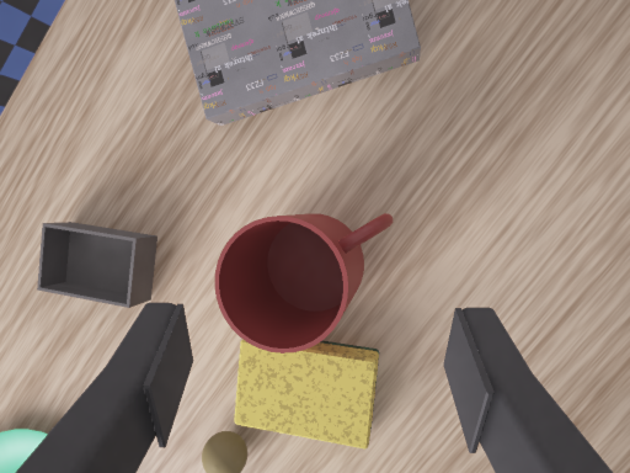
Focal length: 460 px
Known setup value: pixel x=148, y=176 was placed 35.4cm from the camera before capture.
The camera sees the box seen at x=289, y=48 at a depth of 29.9cm.
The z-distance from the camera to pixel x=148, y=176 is 35.4cm.
